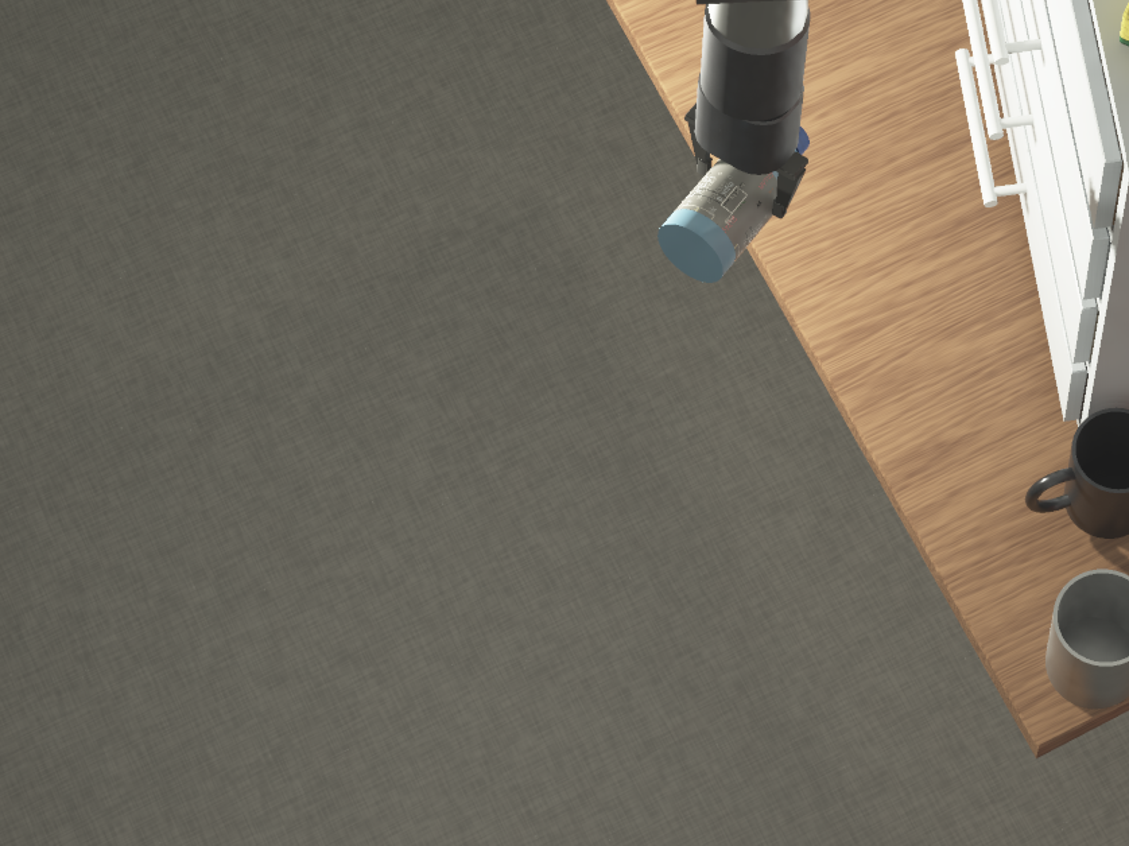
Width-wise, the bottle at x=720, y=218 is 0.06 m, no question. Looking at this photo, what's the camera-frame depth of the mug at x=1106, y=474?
2.6 m

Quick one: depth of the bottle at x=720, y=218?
2.19 m

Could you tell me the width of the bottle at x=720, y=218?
0.06 m

